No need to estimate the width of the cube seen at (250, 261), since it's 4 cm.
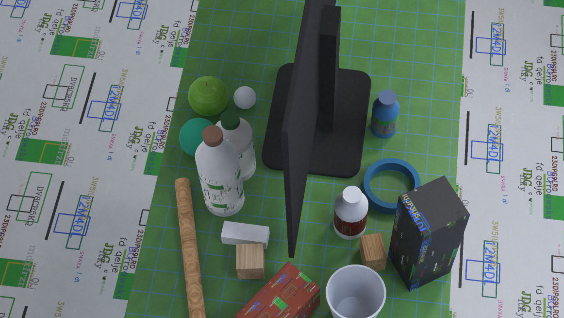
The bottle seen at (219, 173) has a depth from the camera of 125 cm.
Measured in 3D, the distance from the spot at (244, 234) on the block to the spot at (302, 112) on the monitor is 29 cm.
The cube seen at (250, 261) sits 129 cm from the camera.
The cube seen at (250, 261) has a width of 4 cm.
